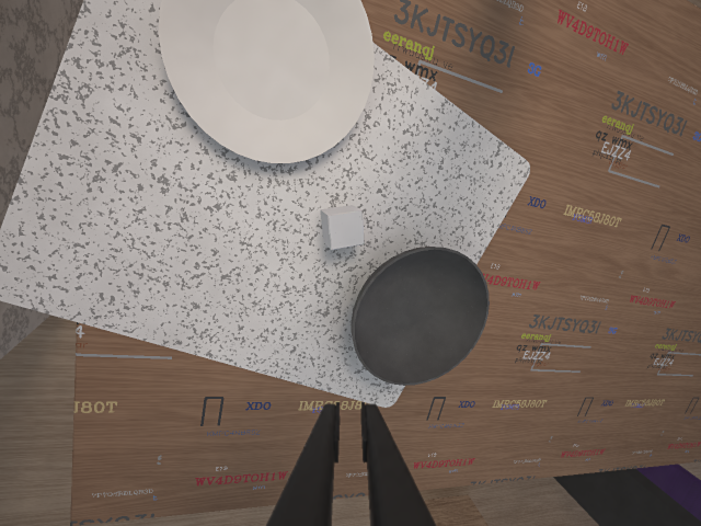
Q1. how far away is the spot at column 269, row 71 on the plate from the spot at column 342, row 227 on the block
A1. The vector from the spot at column 342, row 227 on the block to the spot at column 269, row 71 on the plate has a length of 16.9 cm.

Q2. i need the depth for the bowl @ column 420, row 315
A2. Along the camera's viewing axis, the bowl @ column 420, row 315 is 48.6 cm out.

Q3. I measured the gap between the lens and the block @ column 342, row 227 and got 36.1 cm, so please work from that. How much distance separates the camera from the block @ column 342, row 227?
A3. The camera depth at the block @ column 342, row 227 is 36.1 cm.

